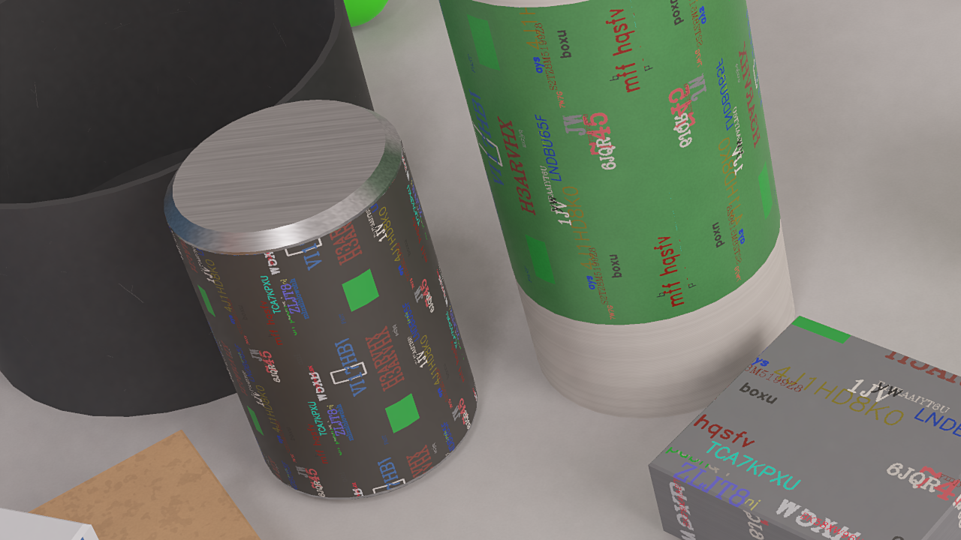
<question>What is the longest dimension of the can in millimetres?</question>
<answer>Around 126mm.</answer>
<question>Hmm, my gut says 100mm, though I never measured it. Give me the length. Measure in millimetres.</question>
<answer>Around 126mm.</answer>
